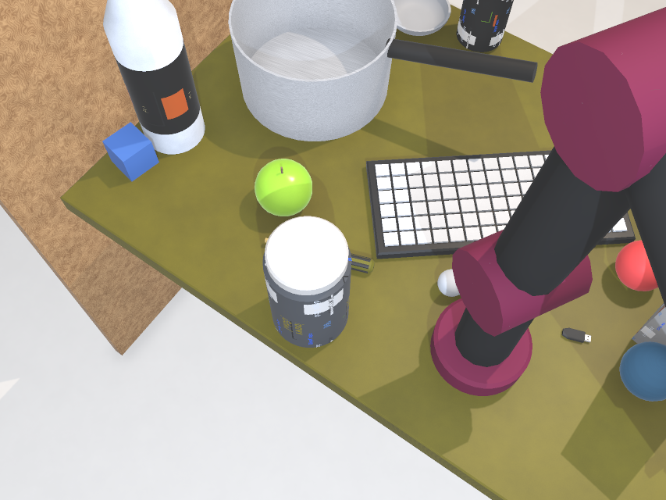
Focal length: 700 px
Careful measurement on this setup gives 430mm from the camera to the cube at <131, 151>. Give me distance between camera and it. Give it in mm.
430

